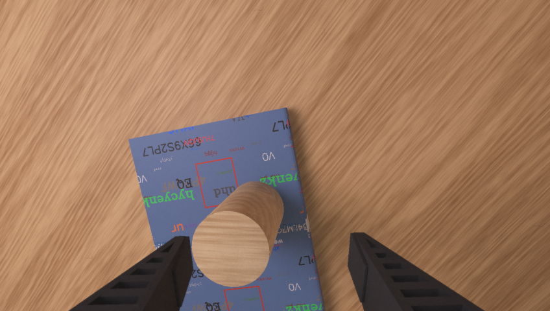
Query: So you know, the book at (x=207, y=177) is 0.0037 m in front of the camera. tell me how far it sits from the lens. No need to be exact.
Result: That 0.0037 m doesn't fit this picture. I'd estimate 0.26 m.
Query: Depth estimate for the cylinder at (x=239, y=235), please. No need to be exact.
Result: 0.18 m.
